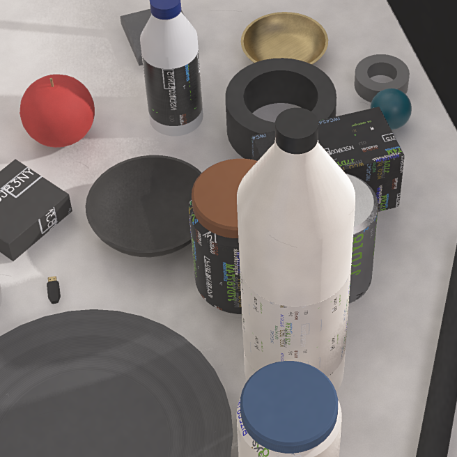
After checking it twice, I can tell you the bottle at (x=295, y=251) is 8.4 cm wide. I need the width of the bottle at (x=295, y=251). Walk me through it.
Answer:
Real size = 8.4 cm (your figure)
So the width is 8.4 cm.
